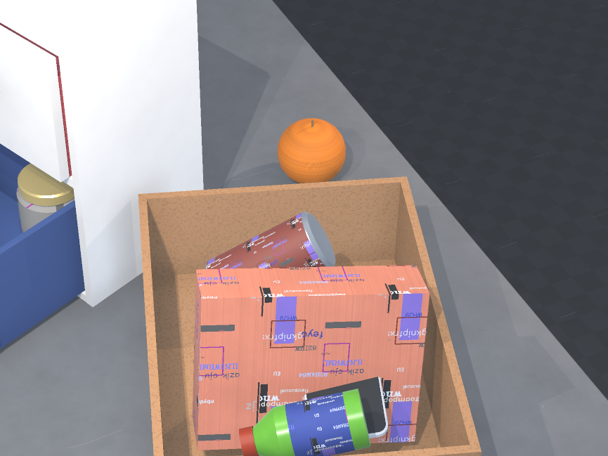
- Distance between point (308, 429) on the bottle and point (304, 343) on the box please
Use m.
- 0.09 m.
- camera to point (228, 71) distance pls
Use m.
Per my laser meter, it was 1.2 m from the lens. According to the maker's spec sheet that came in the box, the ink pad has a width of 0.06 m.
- 1.2 m.
